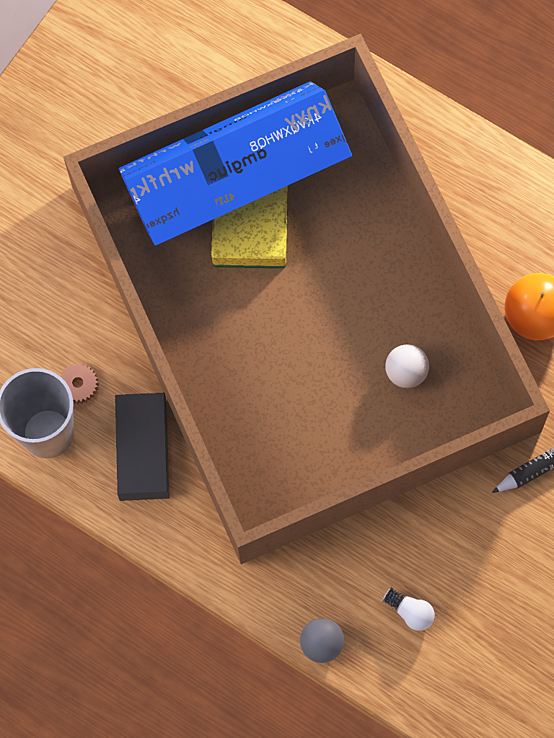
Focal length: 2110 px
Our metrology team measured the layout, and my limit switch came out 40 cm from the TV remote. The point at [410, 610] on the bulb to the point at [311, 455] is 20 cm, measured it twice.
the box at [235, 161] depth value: 221 cm.
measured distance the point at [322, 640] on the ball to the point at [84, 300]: 46 cm.
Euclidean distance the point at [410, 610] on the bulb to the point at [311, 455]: 20 cm.
